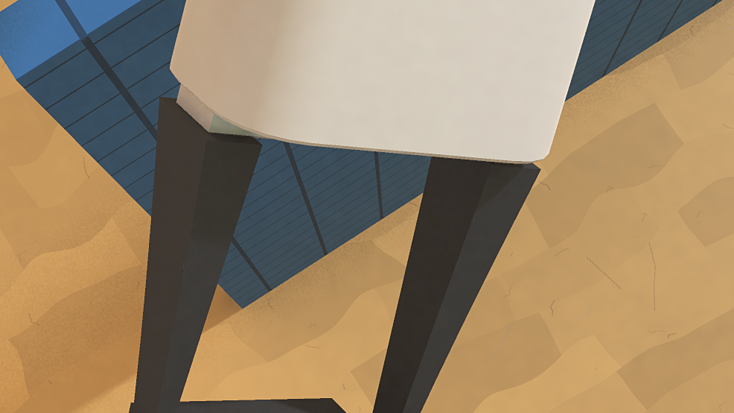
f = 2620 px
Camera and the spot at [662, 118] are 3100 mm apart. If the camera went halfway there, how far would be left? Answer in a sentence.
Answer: That would be 1550 mm.
